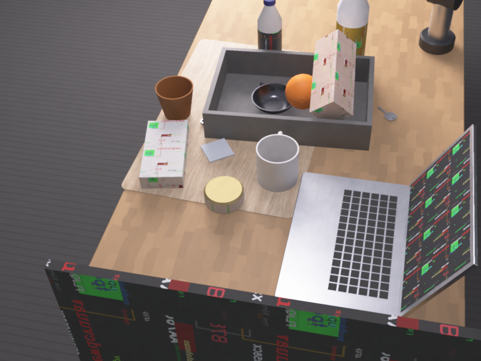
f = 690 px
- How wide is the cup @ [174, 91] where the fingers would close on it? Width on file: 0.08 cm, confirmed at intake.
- I think there's been a mix-up: it looks like 0.08 metres, not 0.08 cm.
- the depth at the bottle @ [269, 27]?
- 1.7 metres
